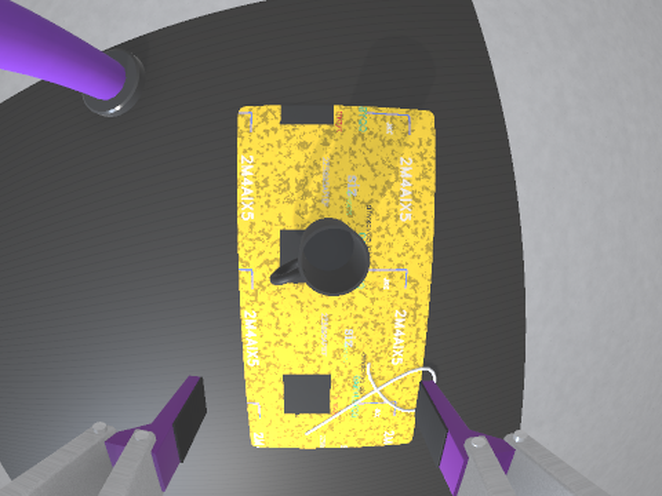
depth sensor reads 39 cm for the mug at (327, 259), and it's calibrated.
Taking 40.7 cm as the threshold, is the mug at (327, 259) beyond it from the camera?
no
